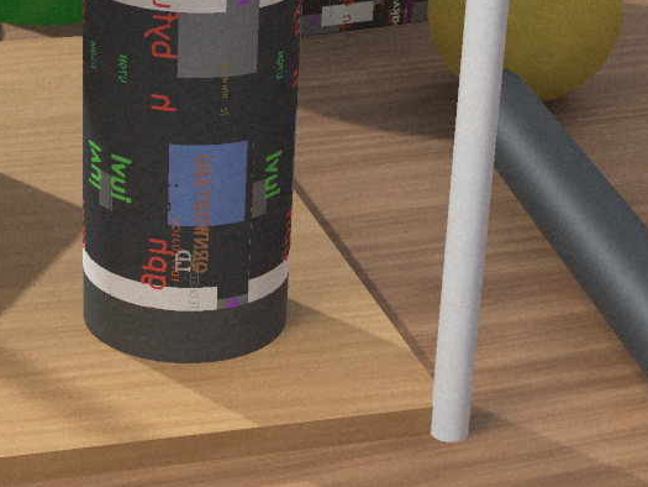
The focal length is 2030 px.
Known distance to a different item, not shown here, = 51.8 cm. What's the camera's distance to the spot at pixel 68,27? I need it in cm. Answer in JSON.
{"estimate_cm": 75.7}
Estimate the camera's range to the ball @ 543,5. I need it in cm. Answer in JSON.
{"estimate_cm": 66.7}
